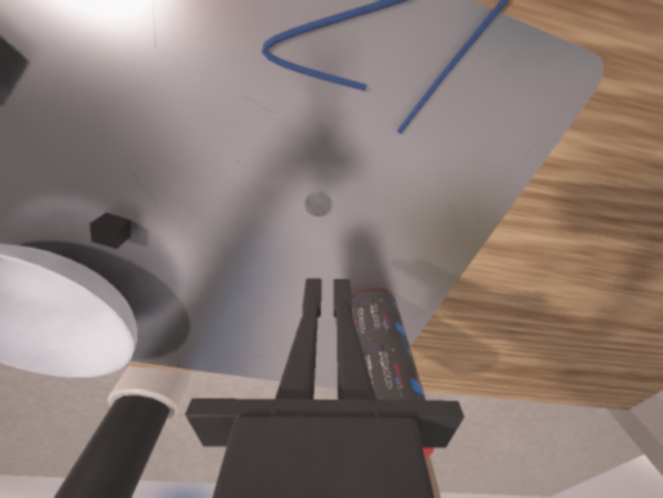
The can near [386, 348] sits 21.3 cm from the camera.
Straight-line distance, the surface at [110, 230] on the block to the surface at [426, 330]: 32.5 cm.
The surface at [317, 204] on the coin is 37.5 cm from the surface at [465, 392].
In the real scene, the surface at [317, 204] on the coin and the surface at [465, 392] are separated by 37.5 cm, point to point.
